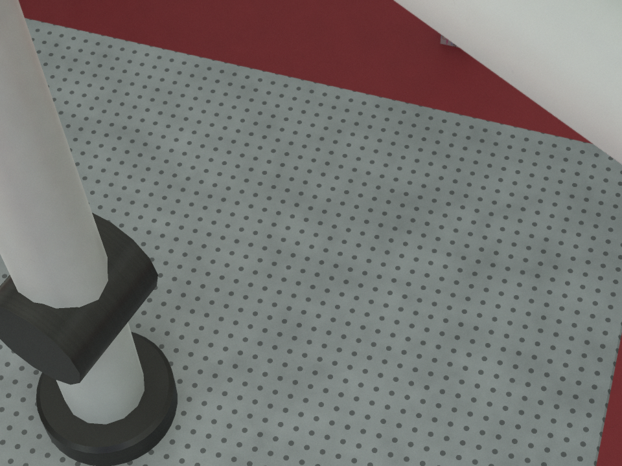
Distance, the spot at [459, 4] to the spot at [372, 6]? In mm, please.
2232 mm

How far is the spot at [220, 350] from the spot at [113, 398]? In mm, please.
137 mm

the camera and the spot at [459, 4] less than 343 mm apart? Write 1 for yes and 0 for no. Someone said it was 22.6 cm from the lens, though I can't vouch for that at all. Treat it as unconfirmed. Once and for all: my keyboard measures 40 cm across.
0

